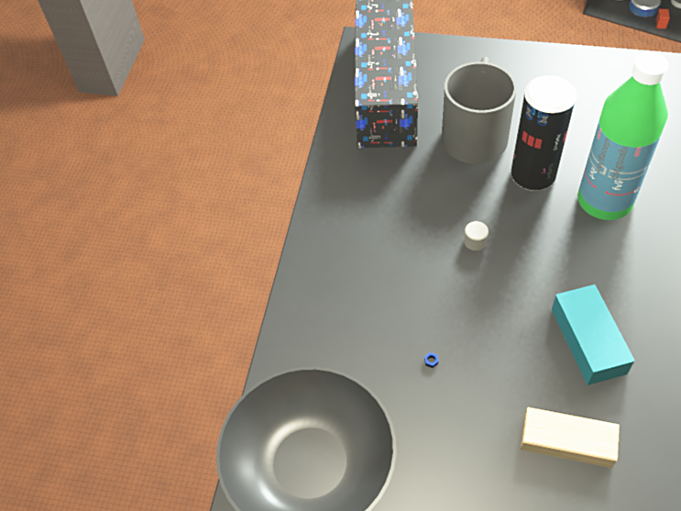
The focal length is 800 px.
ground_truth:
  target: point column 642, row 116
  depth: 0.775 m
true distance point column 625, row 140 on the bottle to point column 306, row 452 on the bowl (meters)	0.439
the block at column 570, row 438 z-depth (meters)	0.733
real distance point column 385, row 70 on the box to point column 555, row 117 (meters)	0.225
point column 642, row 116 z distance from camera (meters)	0.775
